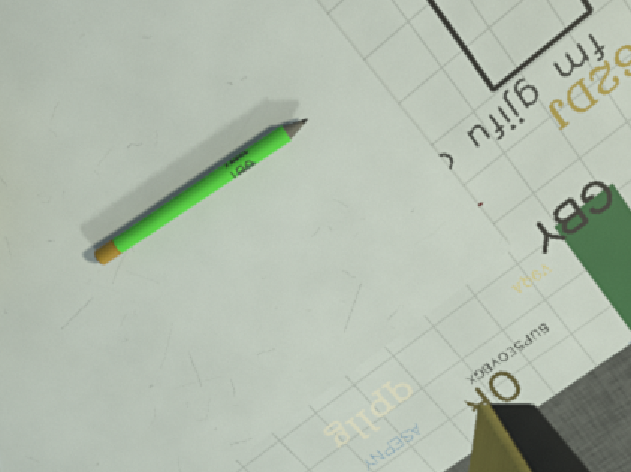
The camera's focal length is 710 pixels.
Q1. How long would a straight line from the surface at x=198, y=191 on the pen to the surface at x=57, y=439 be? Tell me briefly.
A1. Just about 15.3 centimeters.

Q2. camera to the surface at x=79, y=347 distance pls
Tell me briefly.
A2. Roughly 33.4 centimeters from the viewpoint.

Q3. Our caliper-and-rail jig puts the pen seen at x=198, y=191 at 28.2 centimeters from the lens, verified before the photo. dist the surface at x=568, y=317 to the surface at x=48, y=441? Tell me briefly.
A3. 24.6 centimeters

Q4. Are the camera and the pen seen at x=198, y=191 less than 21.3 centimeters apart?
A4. No.

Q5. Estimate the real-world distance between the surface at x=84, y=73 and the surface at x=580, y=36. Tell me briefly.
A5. Straight line: 19.4 centimeters.

